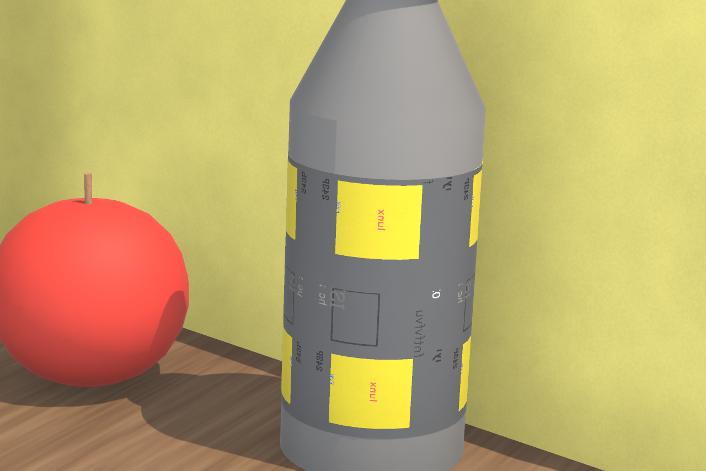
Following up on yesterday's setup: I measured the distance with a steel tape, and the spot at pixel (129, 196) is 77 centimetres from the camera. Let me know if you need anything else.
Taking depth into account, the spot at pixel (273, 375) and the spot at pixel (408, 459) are 12.6 centimetres apart.
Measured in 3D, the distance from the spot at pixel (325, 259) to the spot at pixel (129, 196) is 21.9 centimetres.
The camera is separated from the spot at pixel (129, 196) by 77 centimetres.
